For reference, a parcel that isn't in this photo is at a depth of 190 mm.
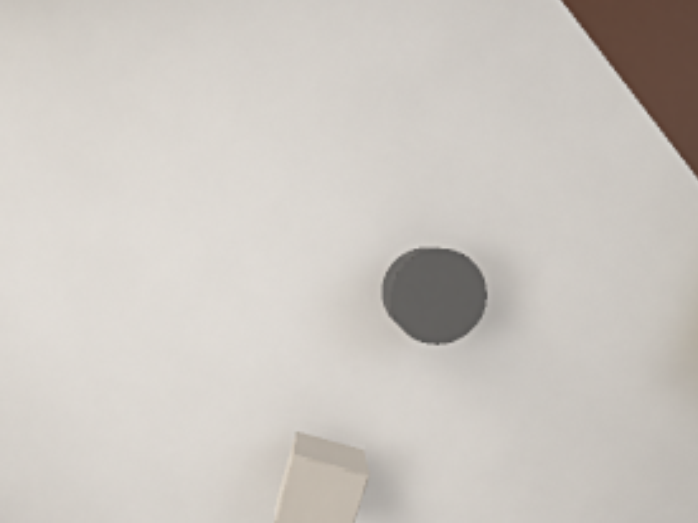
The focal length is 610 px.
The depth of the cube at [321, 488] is 205 mm.
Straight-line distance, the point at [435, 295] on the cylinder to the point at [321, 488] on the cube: 78 mm.
